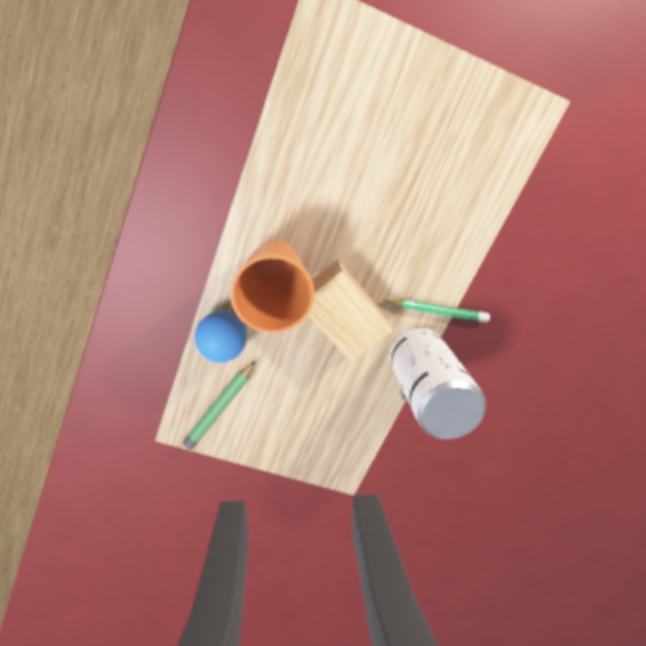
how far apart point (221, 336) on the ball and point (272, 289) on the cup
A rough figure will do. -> 7 centimetres.
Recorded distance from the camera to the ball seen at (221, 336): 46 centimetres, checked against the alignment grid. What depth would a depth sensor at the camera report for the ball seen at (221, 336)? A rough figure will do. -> 46 centimetres.
